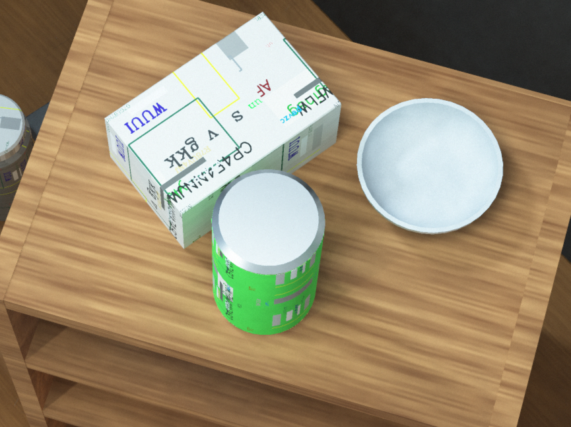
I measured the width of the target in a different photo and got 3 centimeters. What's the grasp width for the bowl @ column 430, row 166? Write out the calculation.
Depth ≈ 116.3 cm
Edges: (357, 166), (502, 166)
Apparent size = 502 − 357 = 145 px
Focal length ≈ 1810 px
Actual size = depth × apparent size ÷ focal length = 116.3 × 145 ÷ 1810 = 9.3 cm
